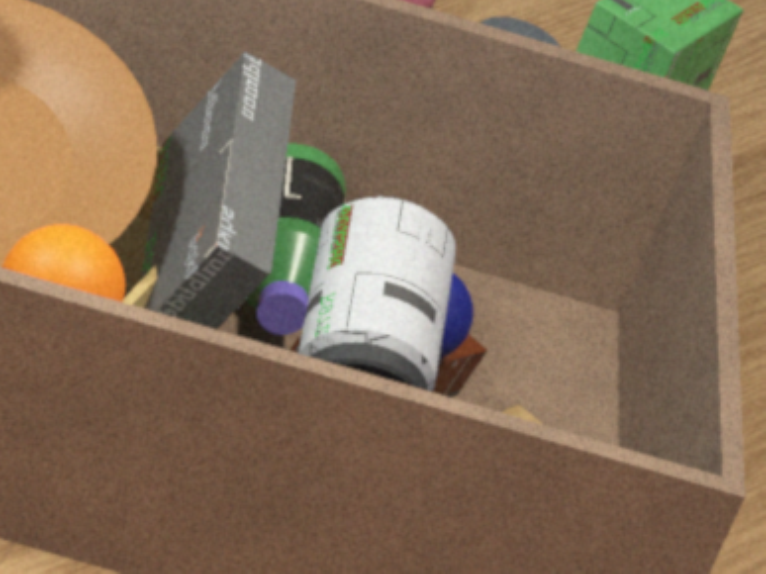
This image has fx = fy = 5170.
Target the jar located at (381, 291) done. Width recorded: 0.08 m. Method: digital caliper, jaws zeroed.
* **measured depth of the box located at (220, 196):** 3.1 m.
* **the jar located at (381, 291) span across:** 0.08 m.
